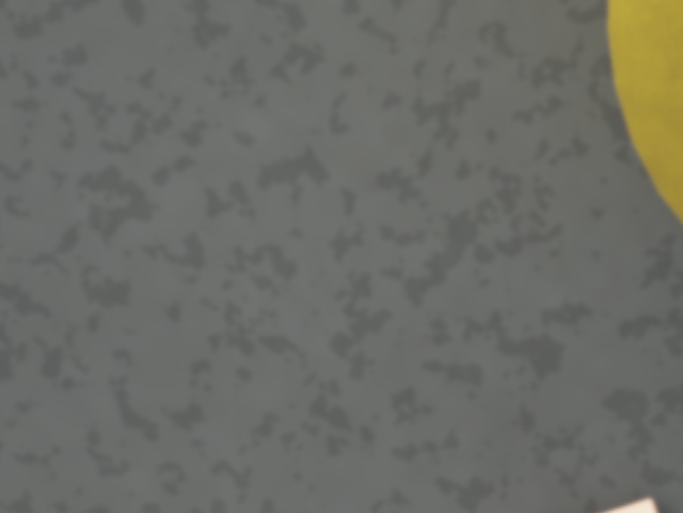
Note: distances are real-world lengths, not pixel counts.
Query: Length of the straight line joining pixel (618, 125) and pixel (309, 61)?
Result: About 1.7 inches.
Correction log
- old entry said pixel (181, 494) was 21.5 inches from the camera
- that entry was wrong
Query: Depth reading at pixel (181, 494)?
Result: About 5.3 inches.
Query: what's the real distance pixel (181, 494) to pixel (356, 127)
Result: About 2.5 inches.
